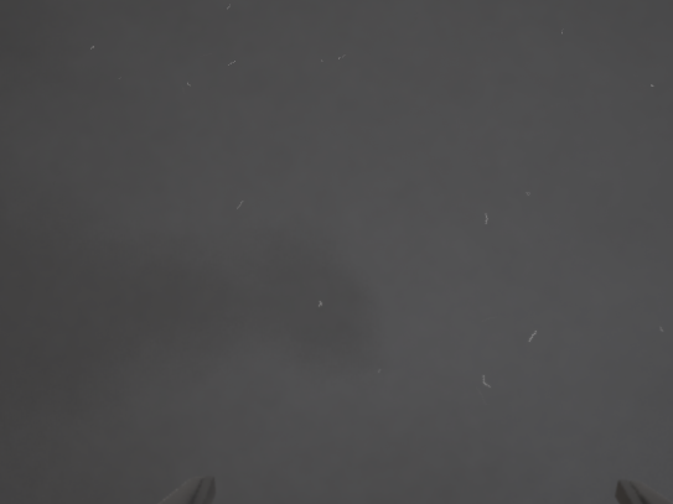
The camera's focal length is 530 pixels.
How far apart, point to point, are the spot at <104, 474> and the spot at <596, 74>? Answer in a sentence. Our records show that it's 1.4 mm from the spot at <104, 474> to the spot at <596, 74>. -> I think there's been a mix-up: it looks like 348 mm, not 1.4 mm.
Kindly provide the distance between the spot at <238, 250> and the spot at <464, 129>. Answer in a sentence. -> My estimate is 149 mm.
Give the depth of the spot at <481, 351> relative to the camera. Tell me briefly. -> About 224 mm.
